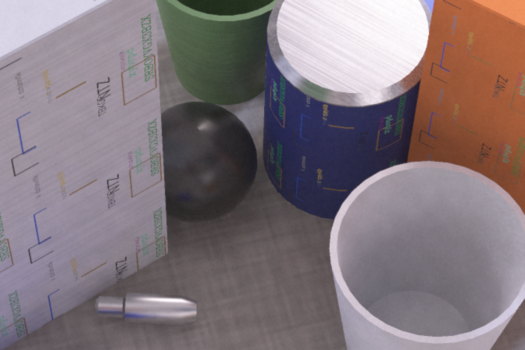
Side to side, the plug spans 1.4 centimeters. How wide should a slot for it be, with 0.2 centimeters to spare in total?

Going by the figure you gave, it's 1.6 centimeters.

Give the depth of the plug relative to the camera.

The camera is 90.8 centimeters from the plug.

